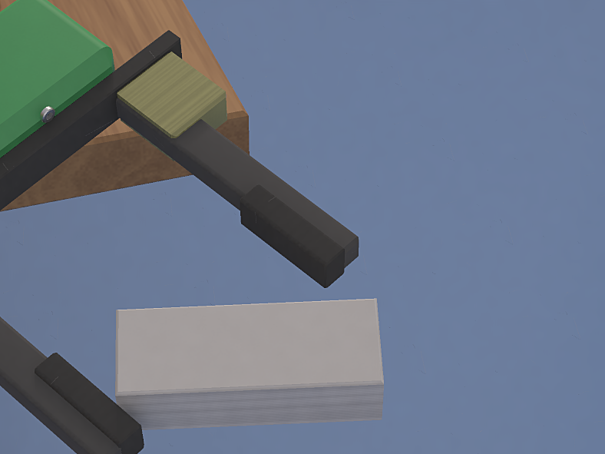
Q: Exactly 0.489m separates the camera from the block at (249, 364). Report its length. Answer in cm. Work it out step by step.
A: Distance from the camera: about 48.9 cm (given)
Edges: (115, 370), (381, 359)
Span in the image = sqrt((381 - 115)^2 + (370 - 359)^2) = 266 px
Focal length: about 1830 px
True span = distance from the camera * span in the image / focal length = 48.9 * 266 / 1830 = 7.1 cm
